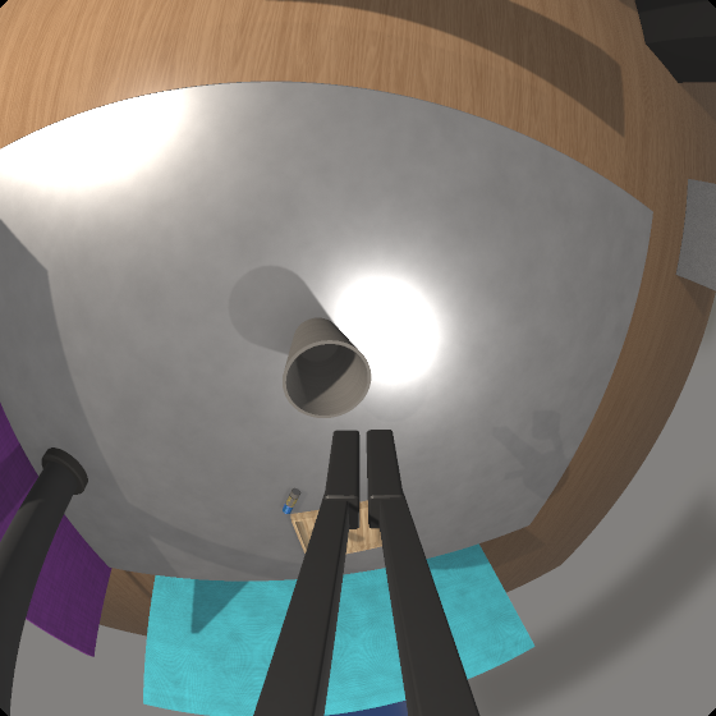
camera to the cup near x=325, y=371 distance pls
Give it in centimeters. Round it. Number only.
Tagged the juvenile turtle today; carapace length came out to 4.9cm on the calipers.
32

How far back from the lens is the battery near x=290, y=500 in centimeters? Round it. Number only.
42

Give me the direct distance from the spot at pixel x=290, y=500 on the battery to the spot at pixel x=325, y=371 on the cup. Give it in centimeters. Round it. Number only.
23

